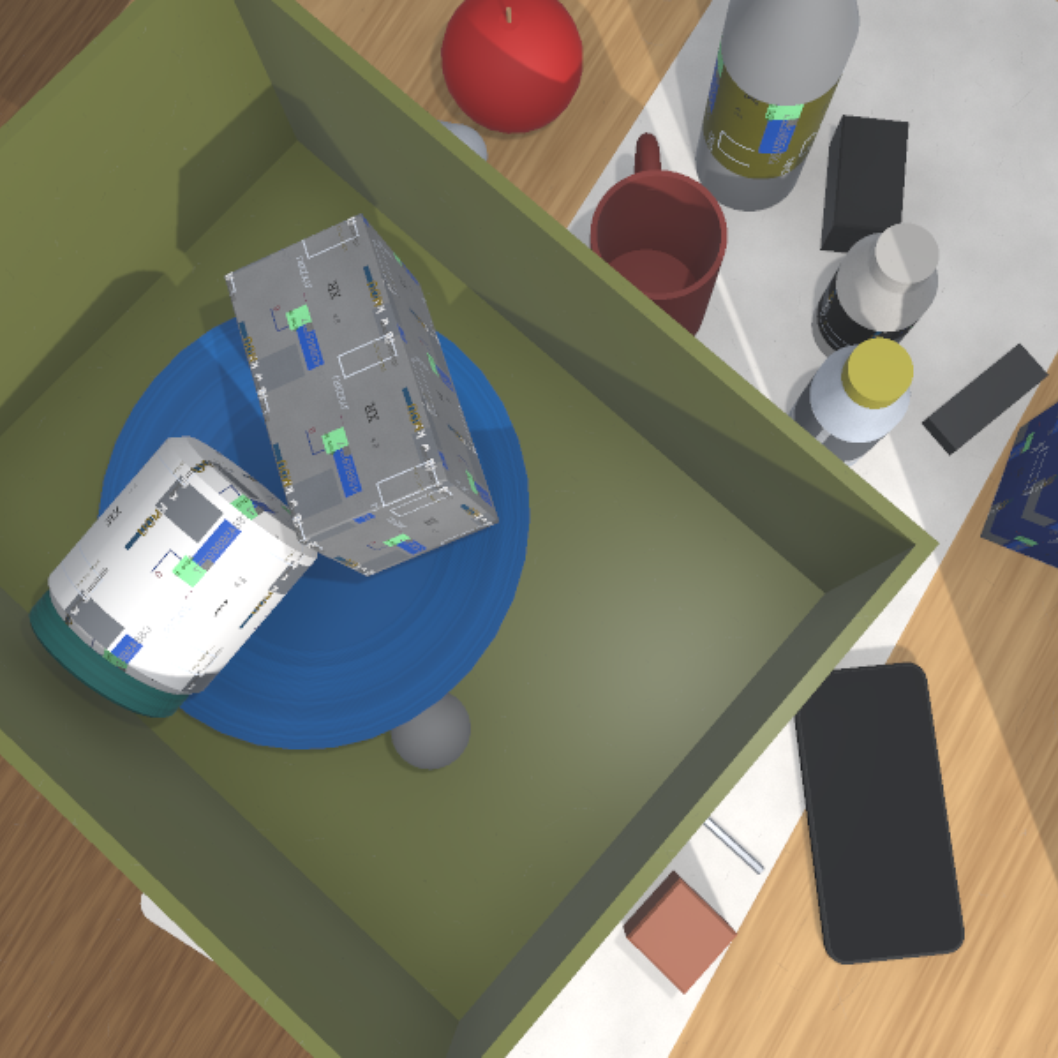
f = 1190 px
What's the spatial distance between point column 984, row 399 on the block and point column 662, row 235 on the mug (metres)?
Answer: 0.195
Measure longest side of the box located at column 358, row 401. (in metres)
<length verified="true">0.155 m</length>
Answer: 0.155
